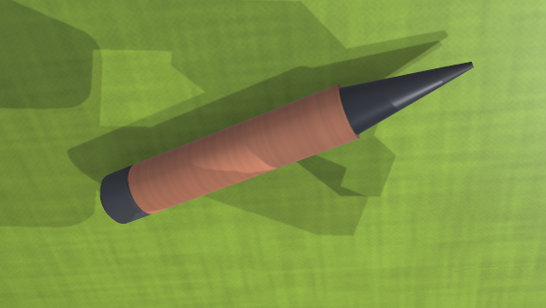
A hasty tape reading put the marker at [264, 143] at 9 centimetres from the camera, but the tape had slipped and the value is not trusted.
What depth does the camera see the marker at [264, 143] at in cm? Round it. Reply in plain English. Maybe 12 centimetres.
